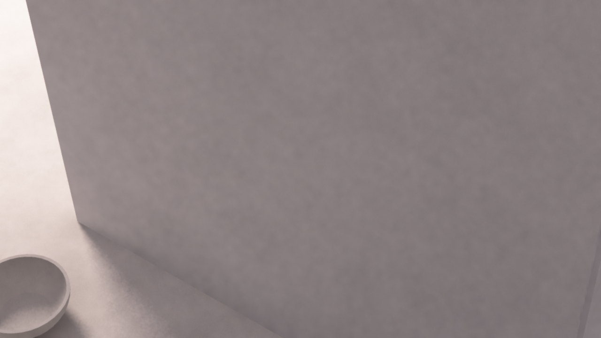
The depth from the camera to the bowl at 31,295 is 108.3 centimetres.
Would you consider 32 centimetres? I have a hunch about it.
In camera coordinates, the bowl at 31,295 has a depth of 108.3 centimetres.
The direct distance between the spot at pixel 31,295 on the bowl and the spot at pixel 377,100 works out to 44.1 centimetres.
